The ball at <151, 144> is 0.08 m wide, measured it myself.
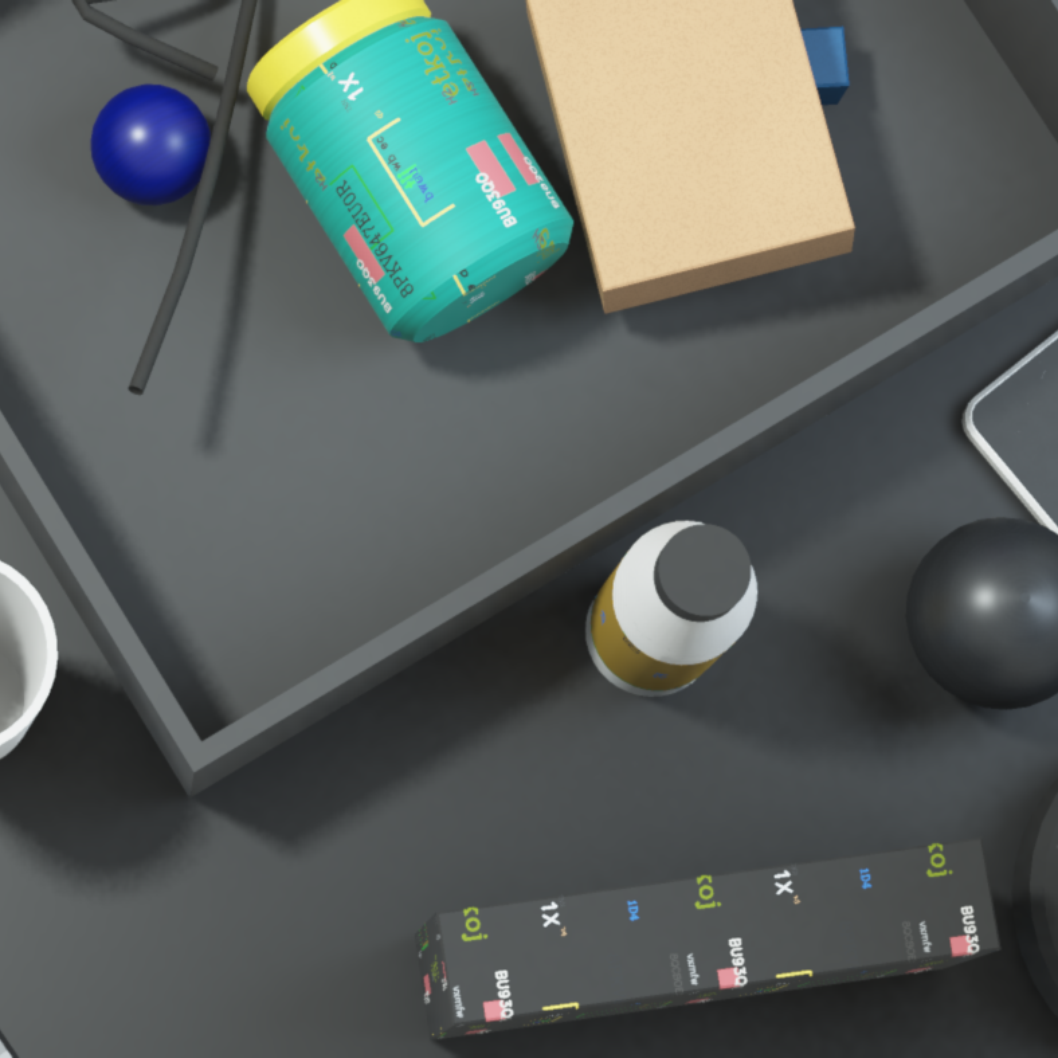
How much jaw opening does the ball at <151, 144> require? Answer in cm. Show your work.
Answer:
Actual size ≈ 8.0 cm, as given
So the width is 8.0 cm.
